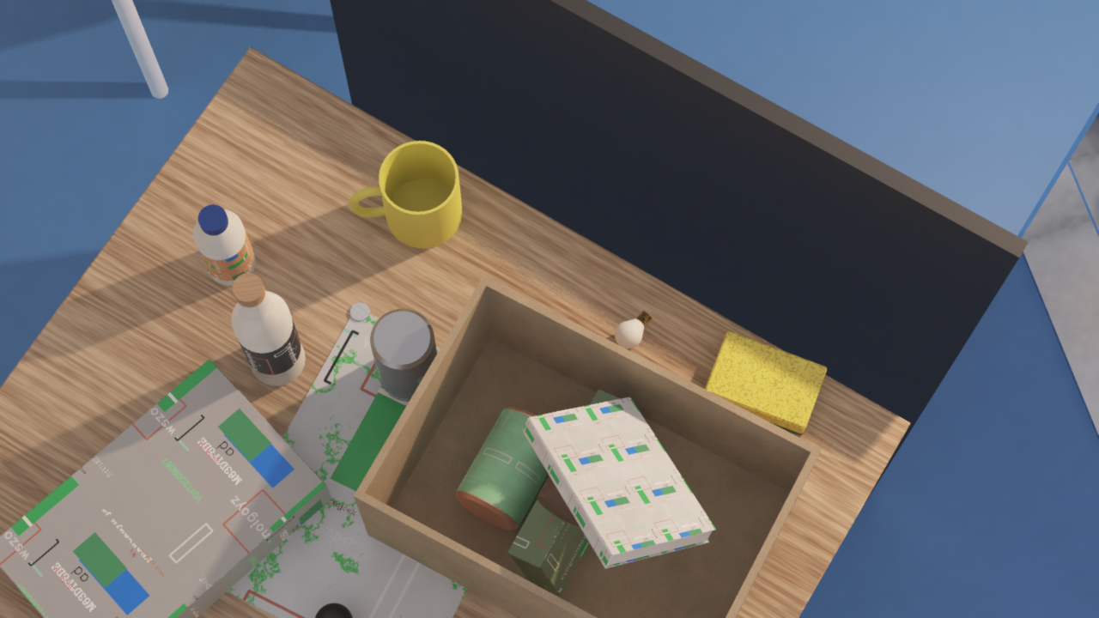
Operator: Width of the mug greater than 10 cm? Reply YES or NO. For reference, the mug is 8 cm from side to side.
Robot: NO.
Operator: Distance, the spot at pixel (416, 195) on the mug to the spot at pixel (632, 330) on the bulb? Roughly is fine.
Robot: 21 cm.
